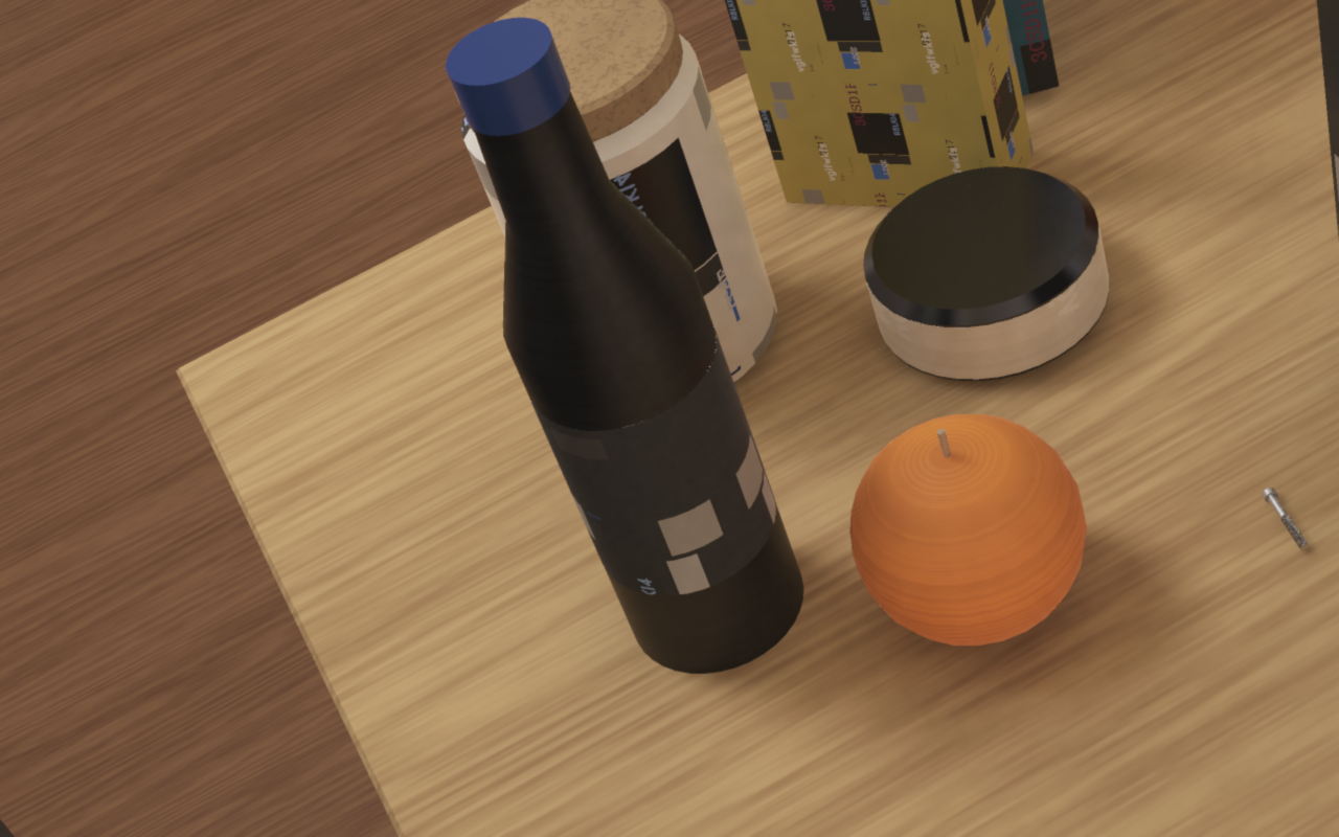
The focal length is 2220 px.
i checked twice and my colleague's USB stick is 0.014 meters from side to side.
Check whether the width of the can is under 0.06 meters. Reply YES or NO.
NO.
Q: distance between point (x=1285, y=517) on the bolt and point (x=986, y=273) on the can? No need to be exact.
0.14 meters.
